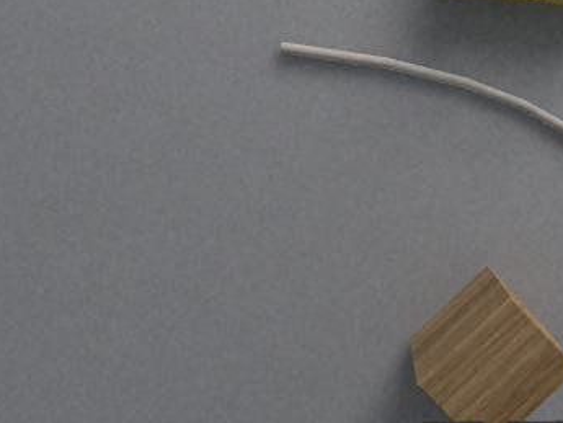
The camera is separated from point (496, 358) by 31.3 centimeters.
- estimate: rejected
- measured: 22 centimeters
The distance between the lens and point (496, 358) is 22 centimeters.
